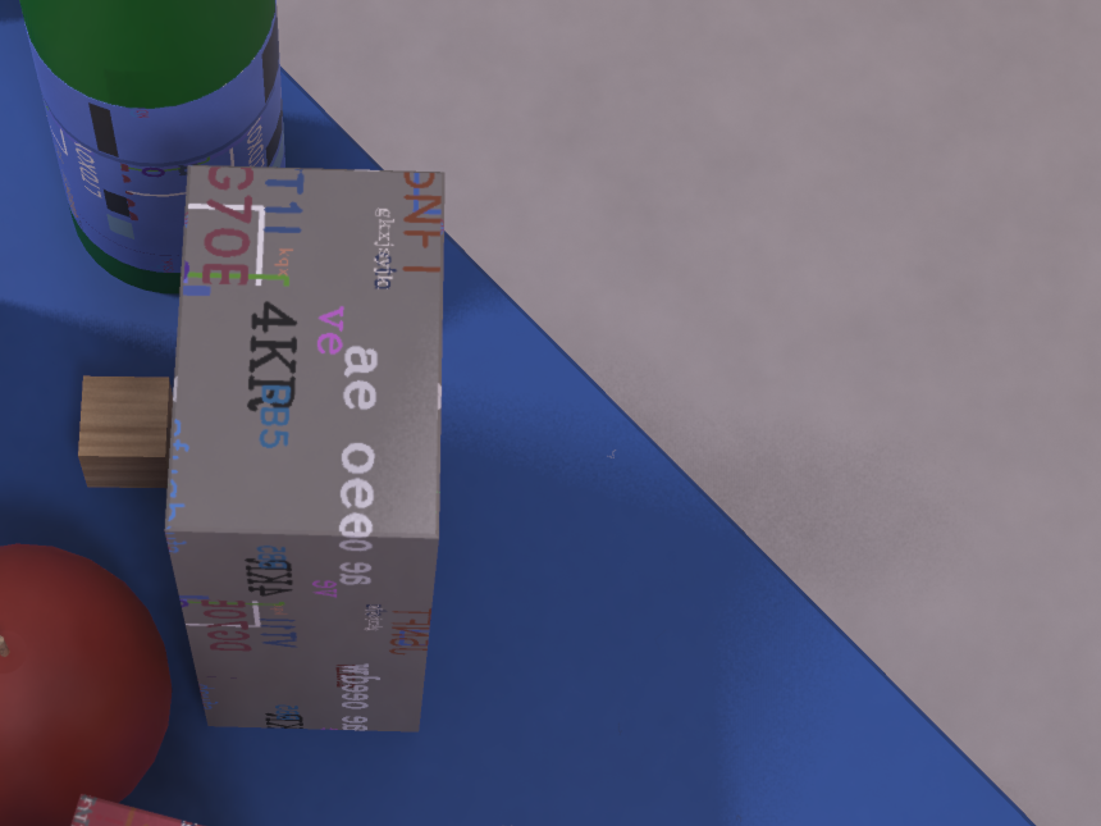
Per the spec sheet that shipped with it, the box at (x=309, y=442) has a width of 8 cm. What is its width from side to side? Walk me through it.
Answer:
Actual size ~ 8.0 cm (from the question)
No estimate is needed, so the answer is 8.0 cm.
